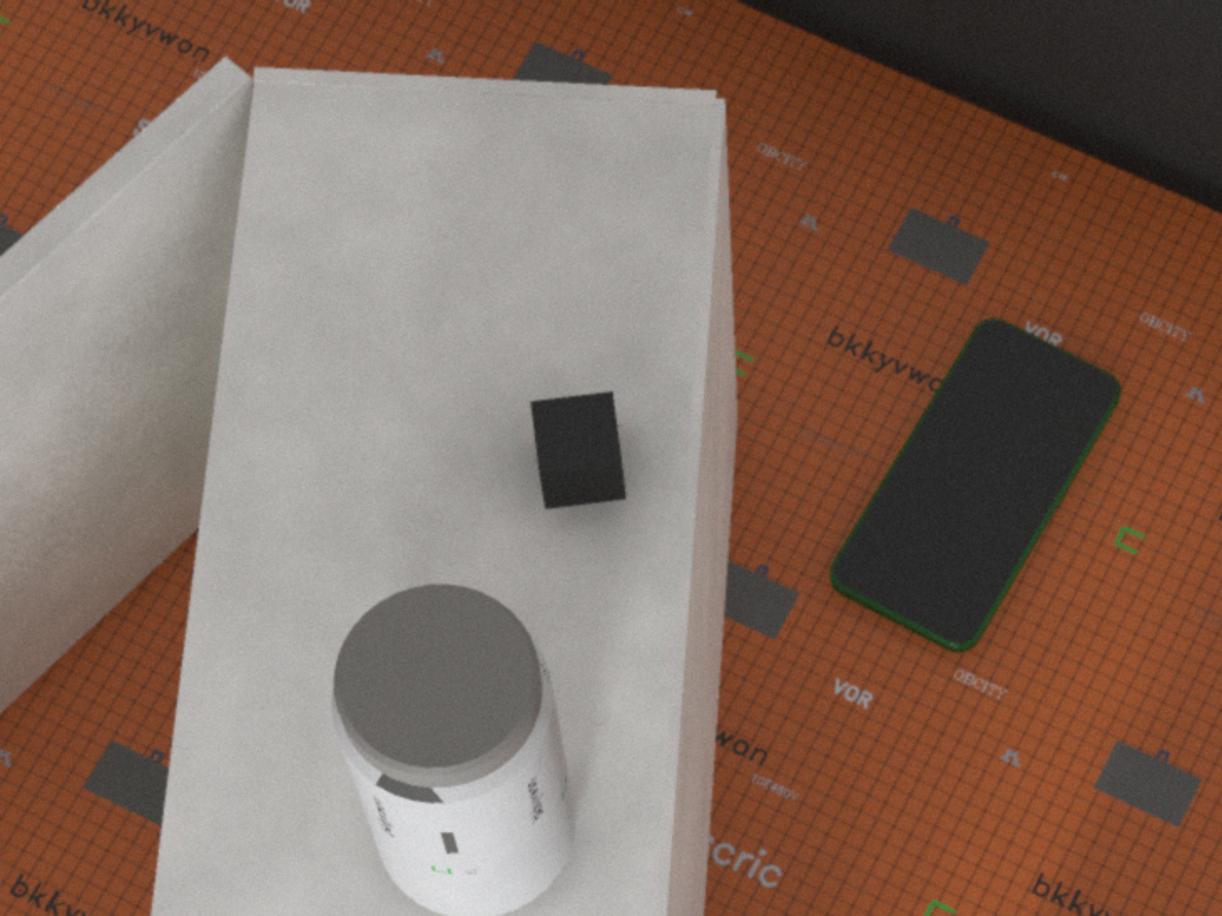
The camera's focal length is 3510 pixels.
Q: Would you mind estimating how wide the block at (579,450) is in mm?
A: 30 mm
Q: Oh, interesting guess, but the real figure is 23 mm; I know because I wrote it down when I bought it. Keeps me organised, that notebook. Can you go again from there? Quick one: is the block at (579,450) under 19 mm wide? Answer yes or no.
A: no
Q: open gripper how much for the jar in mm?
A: 52 mm
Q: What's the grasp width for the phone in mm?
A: 57 mm
